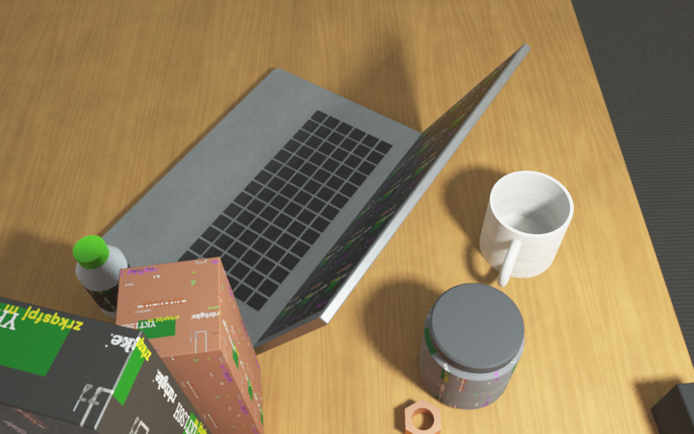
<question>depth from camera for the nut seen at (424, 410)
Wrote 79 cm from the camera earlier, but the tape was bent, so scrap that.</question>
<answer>60.8 cm</answer>
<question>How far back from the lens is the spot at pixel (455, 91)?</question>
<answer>85.6 cm</answer>
